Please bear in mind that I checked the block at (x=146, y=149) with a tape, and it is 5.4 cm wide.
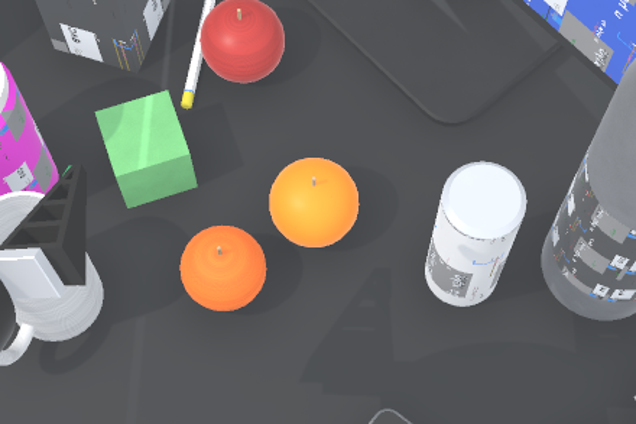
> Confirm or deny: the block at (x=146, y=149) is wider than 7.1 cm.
no
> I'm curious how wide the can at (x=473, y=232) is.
5 cm
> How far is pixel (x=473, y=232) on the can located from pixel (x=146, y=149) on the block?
25.1 cm
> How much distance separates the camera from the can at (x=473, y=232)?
71 cm
